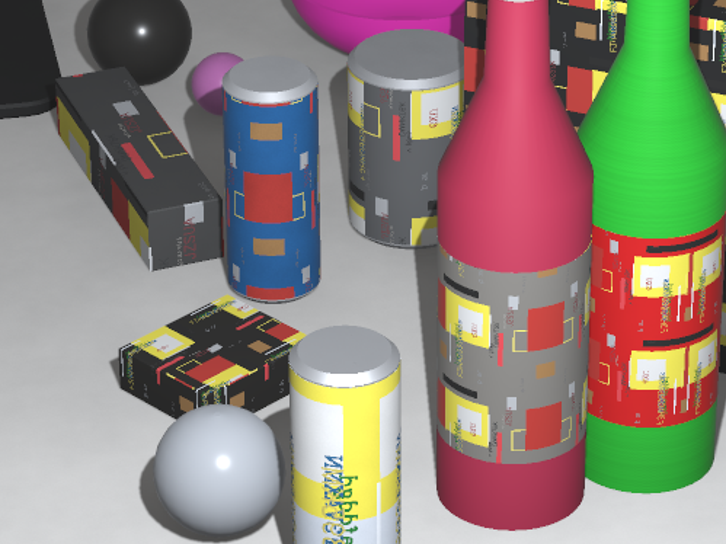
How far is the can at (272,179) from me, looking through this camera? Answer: About 186 centimetres.
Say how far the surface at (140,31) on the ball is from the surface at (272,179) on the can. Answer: About 27 centimetres.
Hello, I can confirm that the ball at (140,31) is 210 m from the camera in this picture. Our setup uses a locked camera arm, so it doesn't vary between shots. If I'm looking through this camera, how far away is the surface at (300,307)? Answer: About 190 centimetres.
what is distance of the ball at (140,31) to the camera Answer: About 210 centimetres, going by the photo. Is 210 m a typo?
